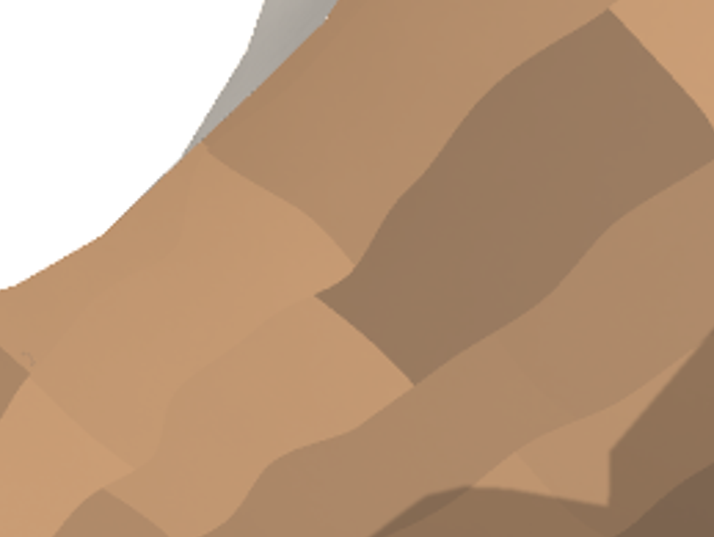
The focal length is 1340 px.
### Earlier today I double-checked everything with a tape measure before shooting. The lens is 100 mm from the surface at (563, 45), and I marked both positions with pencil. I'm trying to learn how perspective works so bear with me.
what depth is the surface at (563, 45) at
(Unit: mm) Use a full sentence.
The surface at (563, 45) sits 100 mm from the camera.

